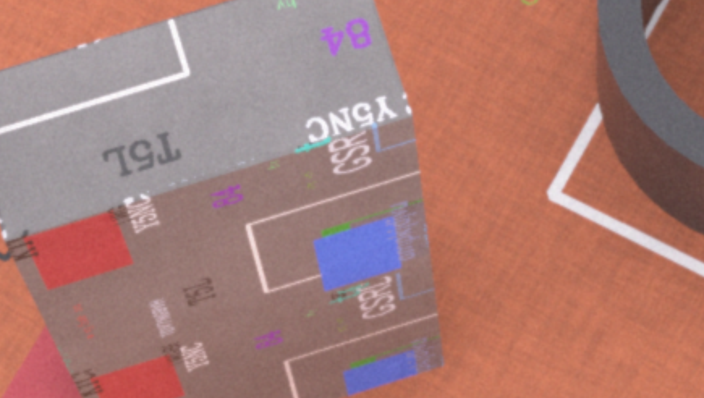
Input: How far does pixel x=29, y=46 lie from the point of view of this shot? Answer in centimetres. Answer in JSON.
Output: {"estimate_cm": 87.3}
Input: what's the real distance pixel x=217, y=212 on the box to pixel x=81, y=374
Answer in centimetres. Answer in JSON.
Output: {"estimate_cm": 8.5}
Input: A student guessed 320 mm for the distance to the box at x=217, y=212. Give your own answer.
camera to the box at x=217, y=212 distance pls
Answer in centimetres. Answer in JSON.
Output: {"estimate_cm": 68.8}
